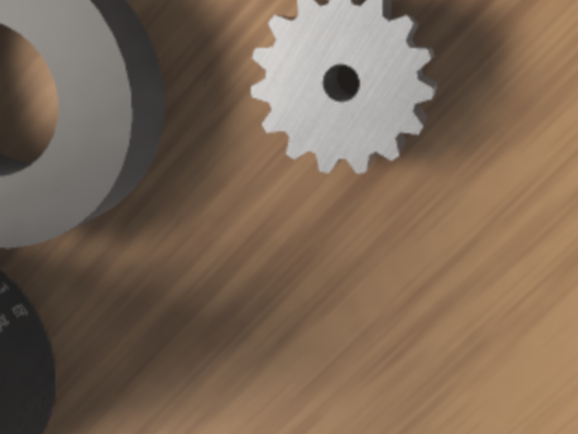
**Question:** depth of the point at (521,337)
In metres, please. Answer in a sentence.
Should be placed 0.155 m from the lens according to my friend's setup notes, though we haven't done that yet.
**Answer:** The camera is separated from the point at (521,337) by 0.189 m.

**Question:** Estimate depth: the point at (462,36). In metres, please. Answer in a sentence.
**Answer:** The point at (462,36) is at a depth of 0.178 m.

